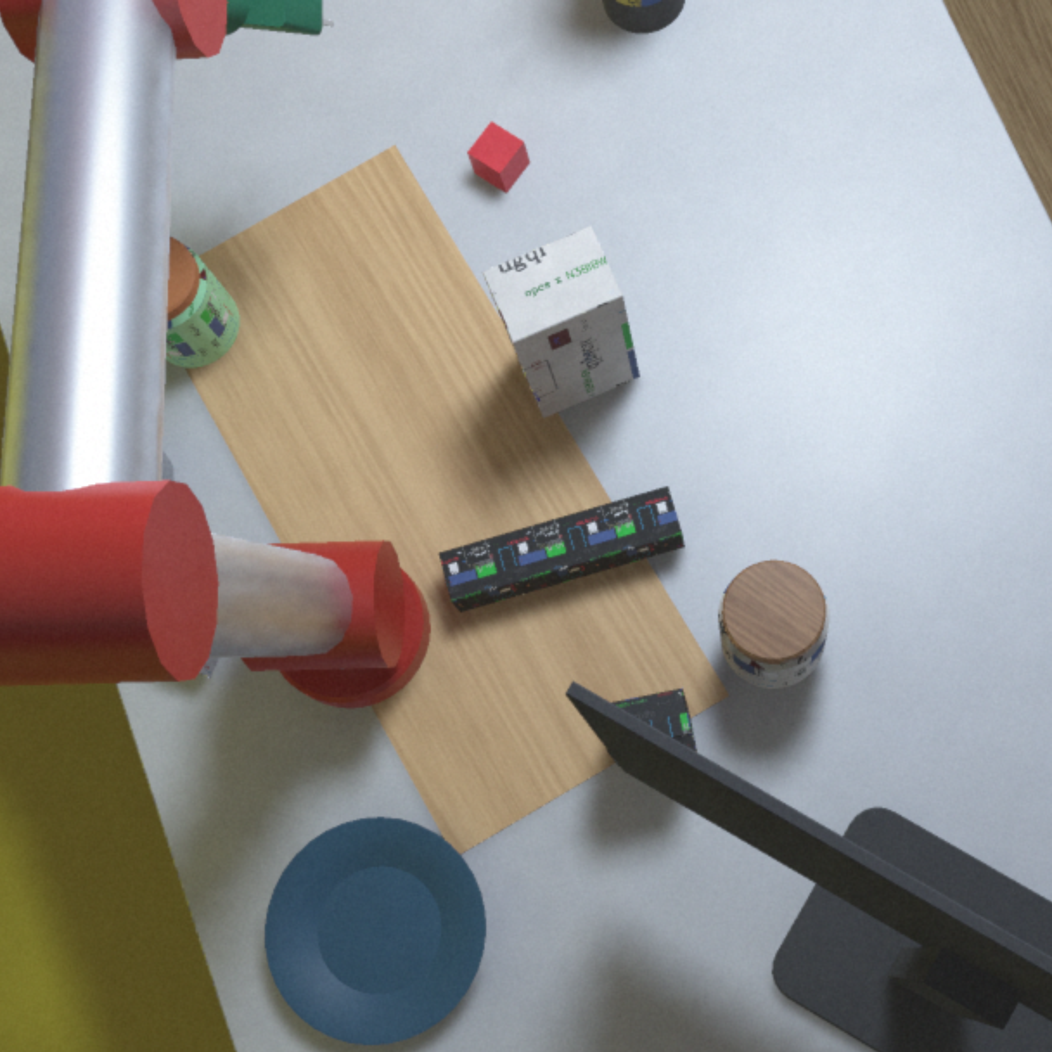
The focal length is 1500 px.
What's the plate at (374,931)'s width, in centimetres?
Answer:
About 17.7 cm
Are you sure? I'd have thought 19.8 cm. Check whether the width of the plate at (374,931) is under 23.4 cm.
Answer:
Yes
